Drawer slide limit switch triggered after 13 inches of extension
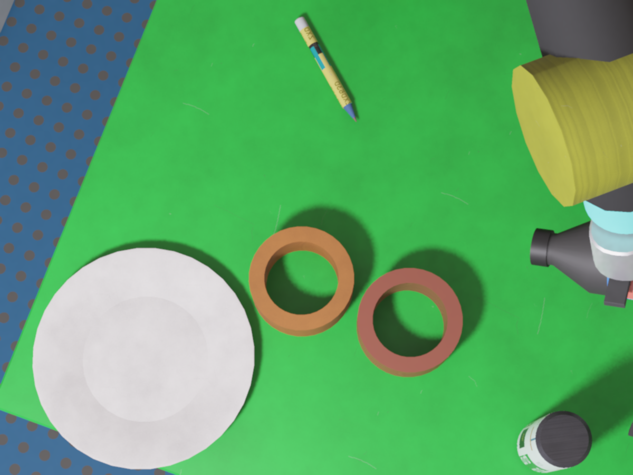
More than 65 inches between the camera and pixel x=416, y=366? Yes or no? No.
